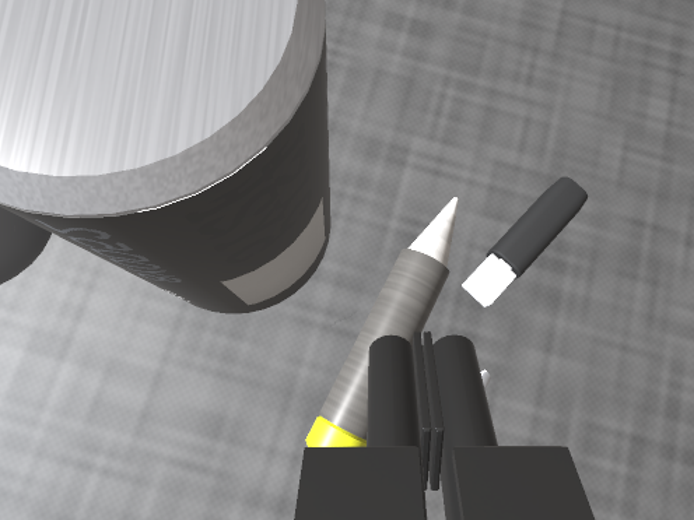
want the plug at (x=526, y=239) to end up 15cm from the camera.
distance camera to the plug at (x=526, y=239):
18cm
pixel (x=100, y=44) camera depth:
7cm
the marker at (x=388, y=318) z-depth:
17cm
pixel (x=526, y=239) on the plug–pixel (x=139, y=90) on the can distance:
14cm
